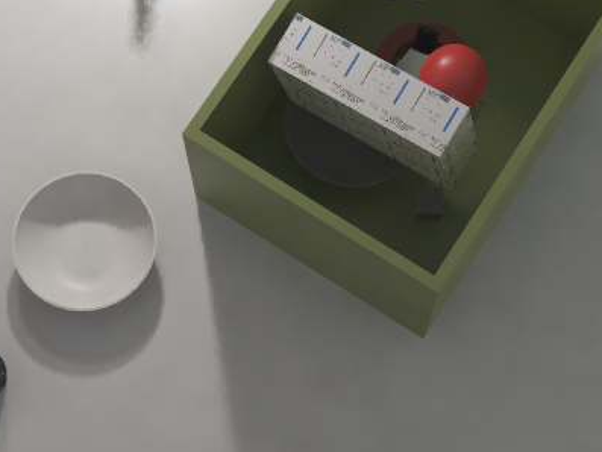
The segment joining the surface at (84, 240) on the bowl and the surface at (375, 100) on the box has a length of 1.3 ft.
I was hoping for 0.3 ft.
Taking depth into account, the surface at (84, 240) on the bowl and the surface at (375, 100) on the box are 1.3 ft apart.
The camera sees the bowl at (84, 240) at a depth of 6.2 ft.
